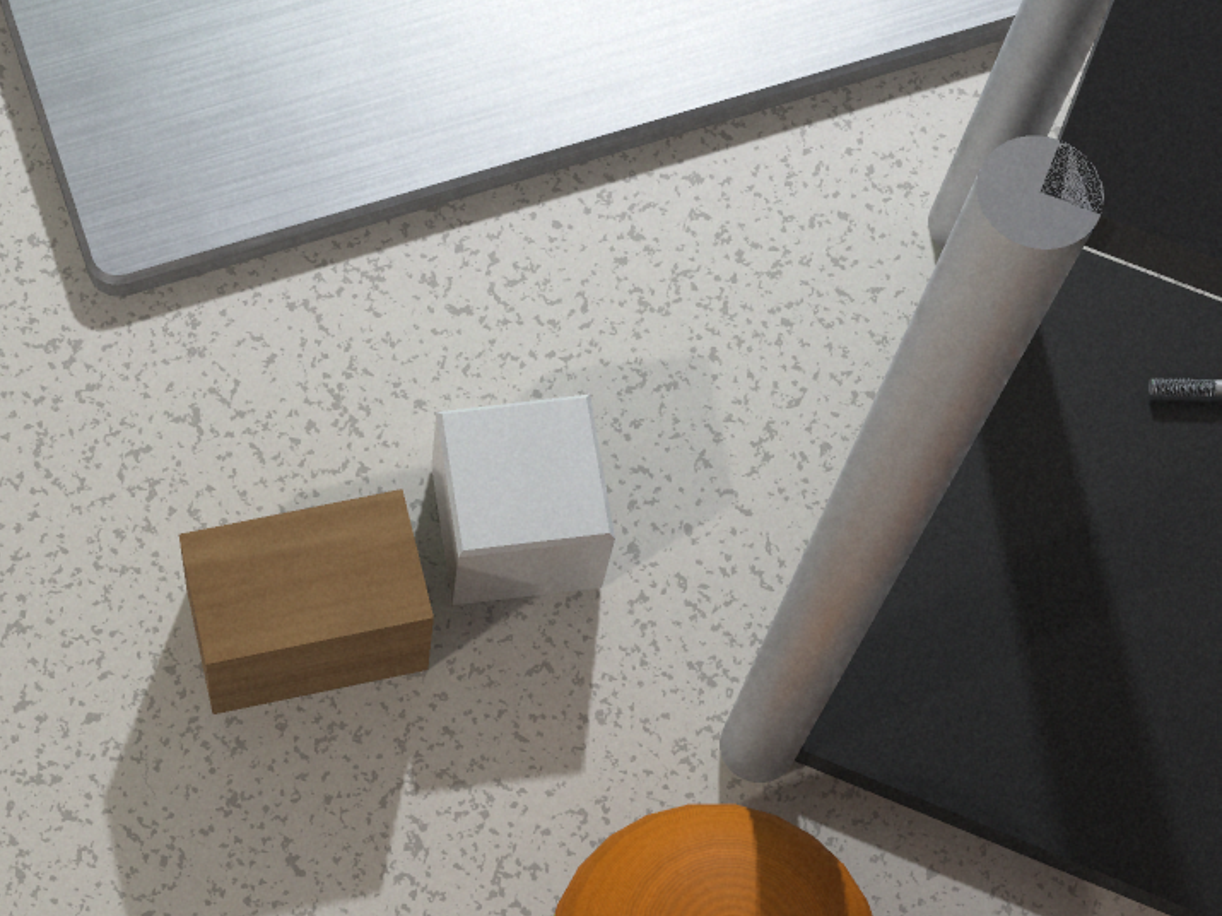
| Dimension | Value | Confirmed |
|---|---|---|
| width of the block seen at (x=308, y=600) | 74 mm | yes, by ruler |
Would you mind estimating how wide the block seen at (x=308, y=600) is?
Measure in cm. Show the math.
True span ≈ 7.4 cm (from the question)
No estimate is needed, so the answer is 7.4 cm.
